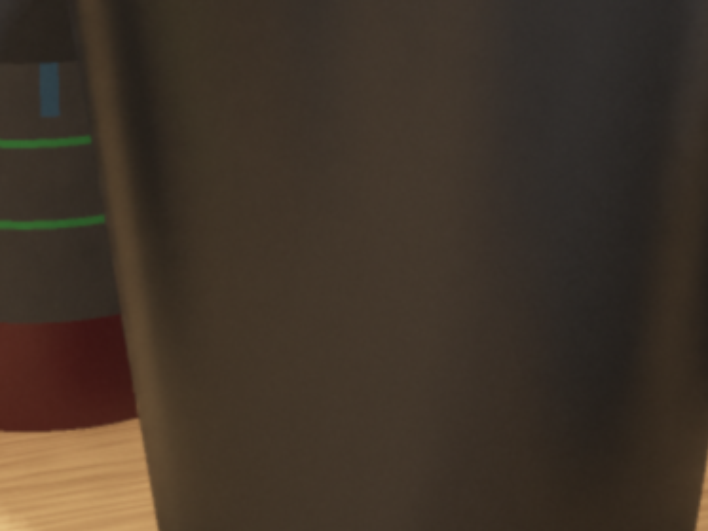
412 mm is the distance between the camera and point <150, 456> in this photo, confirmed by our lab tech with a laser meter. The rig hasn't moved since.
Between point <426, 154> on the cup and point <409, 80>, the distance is 7 mm.
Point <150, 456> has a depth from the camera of 412 mm.
